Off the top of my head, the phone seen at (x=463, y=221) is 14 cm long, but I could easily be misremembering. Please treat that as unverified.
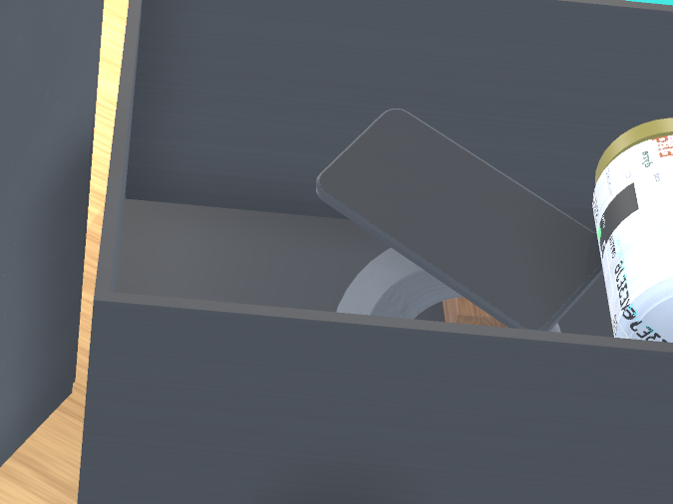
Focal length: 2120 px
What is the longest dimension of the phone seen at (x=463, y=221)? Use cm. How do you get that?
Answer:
Depth: about 109.2 cm
Edges: (351, 143), (578, 298)
Size in pixels = sqrt((578 - 351)^2 + (298 - 143)^2) = 275 px
Physical size = depth * size in pixels / focal length = 109.2 * 275 / 2120 = 14.2 cm
